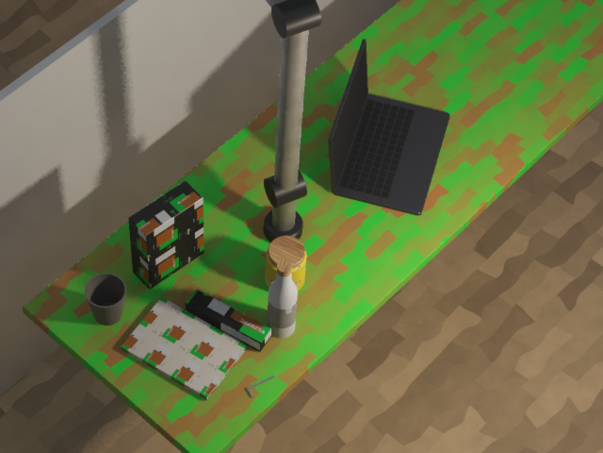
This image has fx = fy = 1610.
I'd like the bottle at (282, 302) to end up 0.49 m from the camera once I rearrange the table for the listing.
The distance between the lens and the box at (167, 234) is 3.35 m.
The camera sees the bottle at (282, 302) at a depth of 3.29 m.
